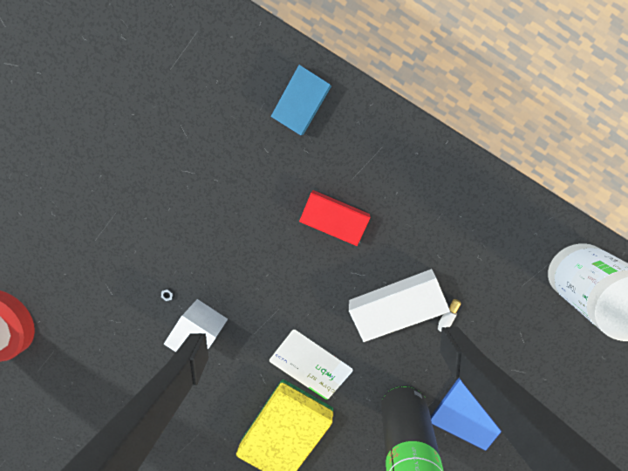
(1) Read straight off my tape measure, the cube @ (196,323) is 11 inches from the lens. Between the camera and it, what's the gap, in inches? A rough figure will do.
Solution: 11
